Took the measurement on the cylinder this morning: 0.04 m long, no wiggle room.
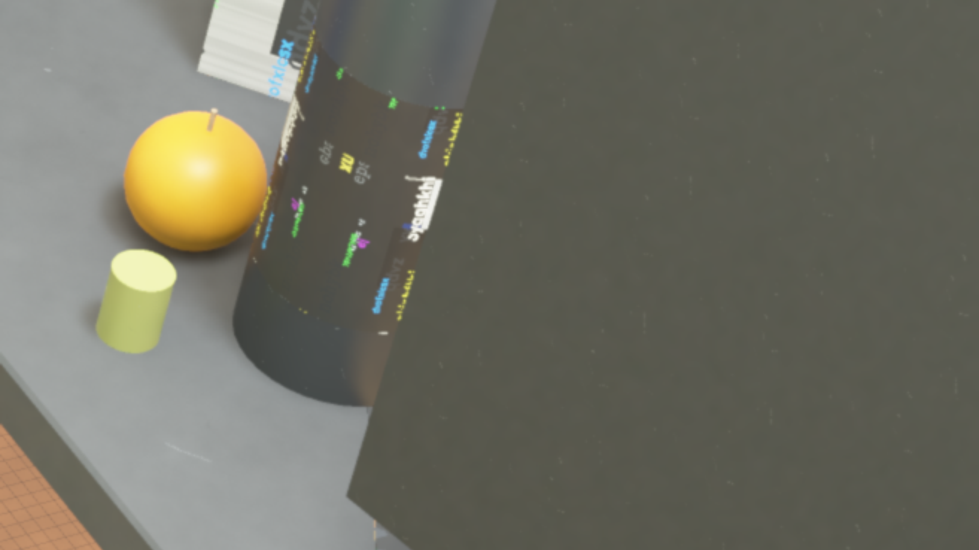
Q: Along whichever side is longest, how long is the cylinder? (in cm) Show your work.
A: Real size = 4.0 cm (as stated)
No estimate is needed, so the answer is 4.0 cm.
